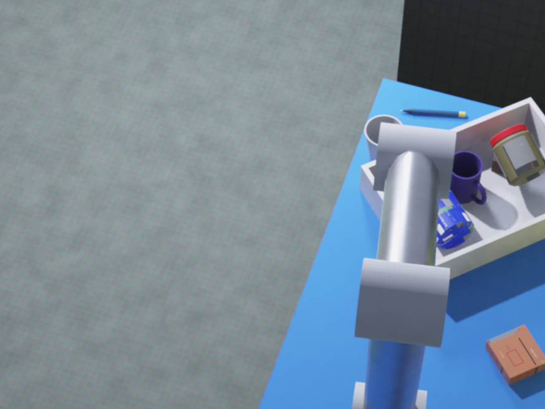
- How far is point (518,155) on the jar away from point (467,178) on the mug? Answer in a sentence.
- The distance from point (518,155) on the jar to point (467,178) on the mug is 0.11 m.
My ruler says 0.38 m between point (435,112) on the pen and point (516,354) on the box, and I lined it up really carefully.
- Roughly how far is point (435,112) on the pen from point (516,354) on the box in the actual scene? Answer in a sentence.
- Measured in 3D, the distance from point (435,112) on the pen to point (516,354) on the box is 0.38 m.
